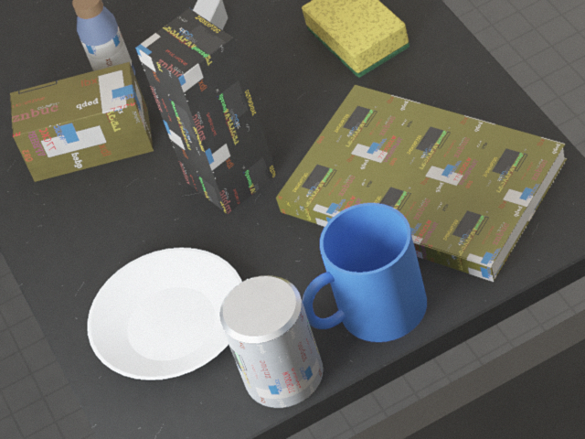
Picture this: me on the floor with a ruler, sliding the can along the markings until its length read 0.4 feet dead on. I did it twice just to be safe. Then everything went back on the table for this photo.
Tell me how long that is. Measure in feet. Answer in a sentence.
You said it's 0.4 feet.
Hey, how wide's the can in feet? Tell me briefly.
0.2 feet
